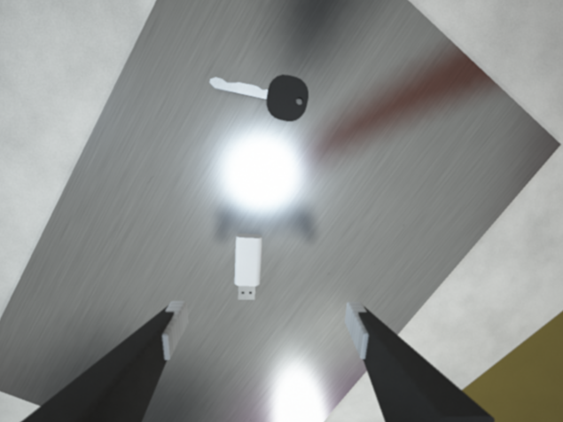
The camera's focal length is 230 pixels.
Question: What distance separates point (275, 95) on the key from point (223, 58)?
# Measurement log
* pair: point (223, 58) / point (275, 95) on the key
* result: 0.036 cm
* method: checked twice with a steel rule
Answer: 0.036 cm can't be right. It looks like about 0.036 metres.

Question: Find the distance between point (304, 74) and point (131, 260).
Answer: 0.165 metres

